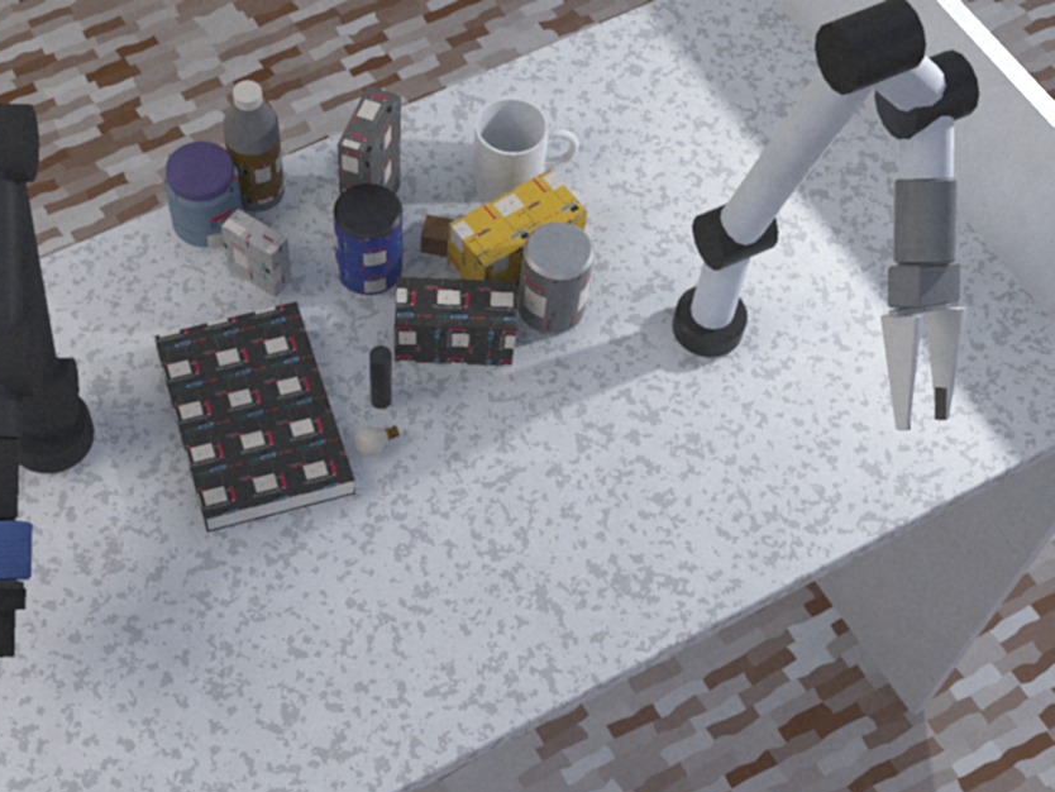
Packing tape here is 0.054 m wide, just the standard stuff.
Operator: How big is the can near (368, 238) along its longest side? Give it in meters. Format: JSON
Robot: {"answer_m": 0.12}
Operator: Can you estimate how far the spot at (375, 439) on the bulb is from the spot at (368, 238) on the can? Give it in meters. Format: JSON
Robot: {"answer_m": 0.21}
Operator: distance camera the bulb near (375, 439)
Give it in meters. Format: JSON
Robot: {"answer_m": 1.79}
